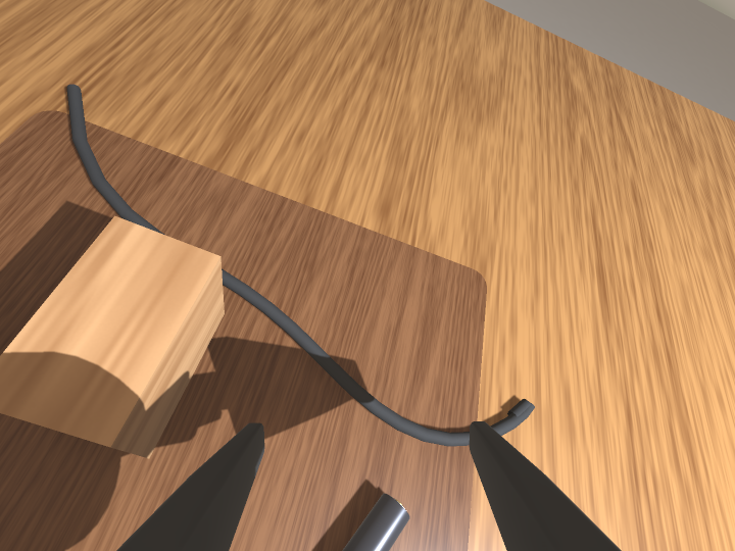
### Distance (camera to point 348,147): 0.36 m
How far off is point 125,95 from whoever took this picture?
about 0.313 m

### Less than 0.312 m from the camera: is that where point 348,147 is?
no

